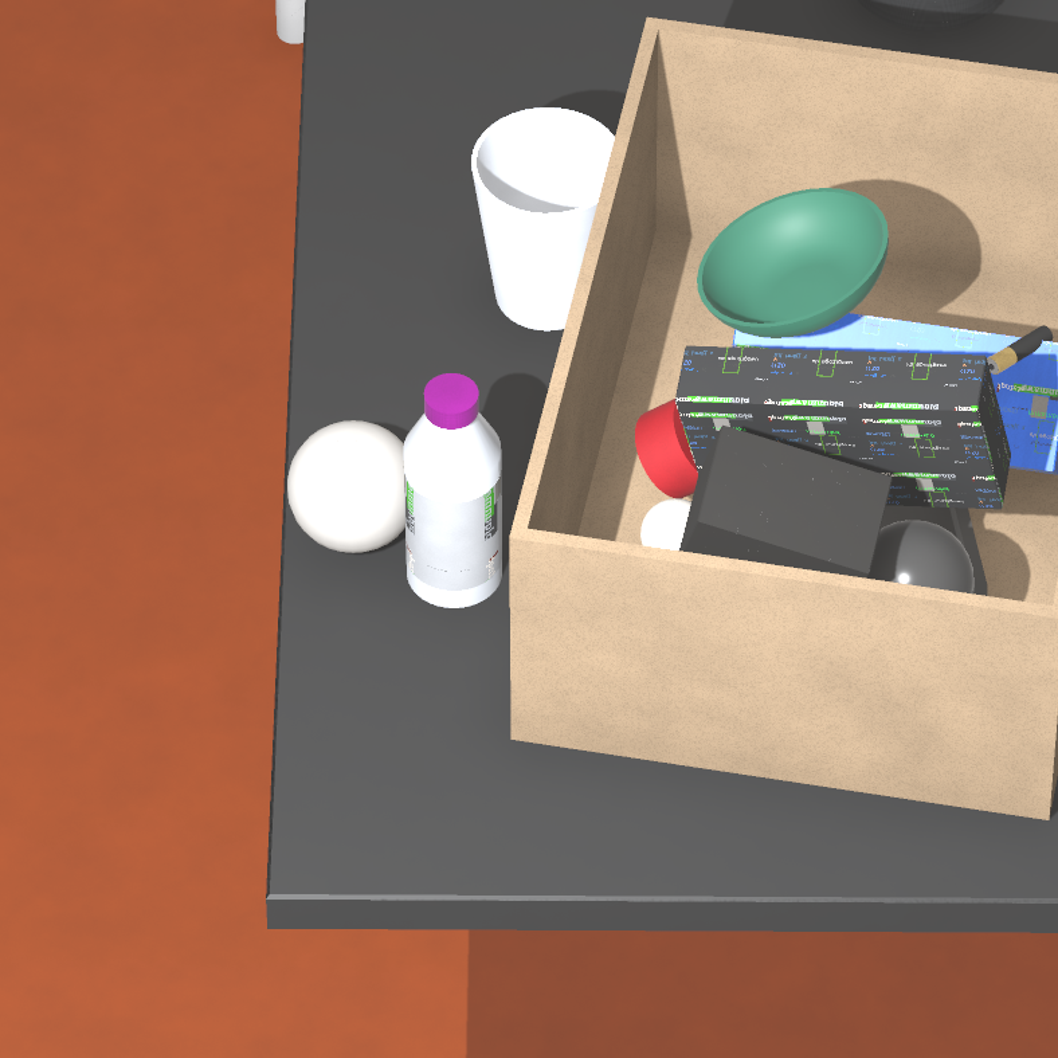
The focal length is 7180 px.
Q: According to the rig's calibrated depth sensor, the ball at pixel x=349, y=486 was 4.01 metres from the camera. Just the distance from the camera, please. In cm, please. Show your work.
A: Distance from the camera ≈ 401.0 cm, as given
Answer: 401.0 cm
